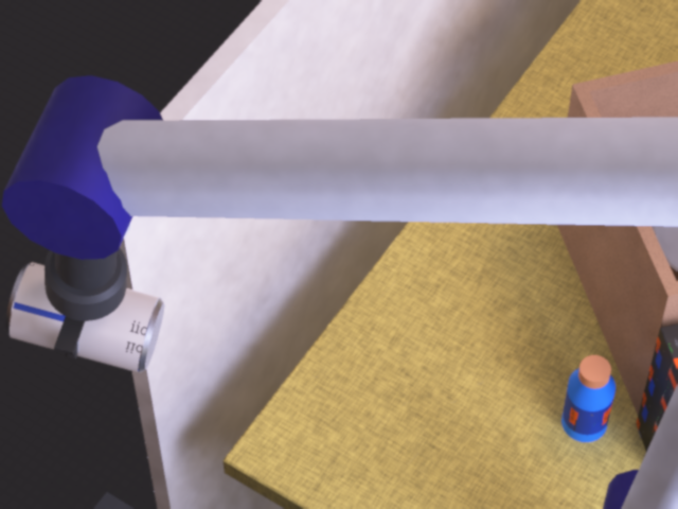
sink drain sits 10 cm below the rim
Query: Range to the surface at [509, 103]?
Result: 213 cm
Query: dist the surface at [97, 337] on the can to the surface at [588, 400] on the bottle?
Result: 51 cm
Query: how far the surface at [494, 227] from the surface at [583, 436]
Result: 27 cm
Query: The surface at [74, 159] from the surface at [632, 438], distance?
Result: 77 cm
